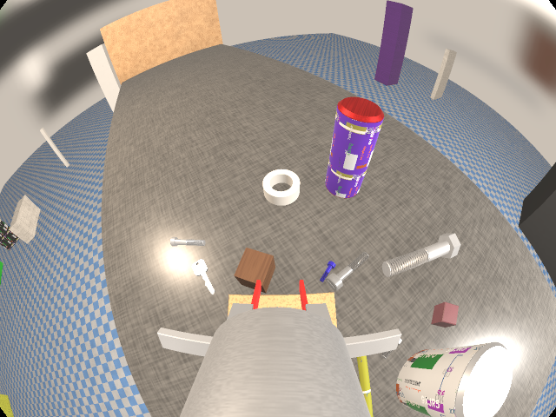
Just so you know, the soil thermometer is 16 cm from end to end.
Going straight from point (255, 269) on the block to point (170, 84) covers 77.6 cm.
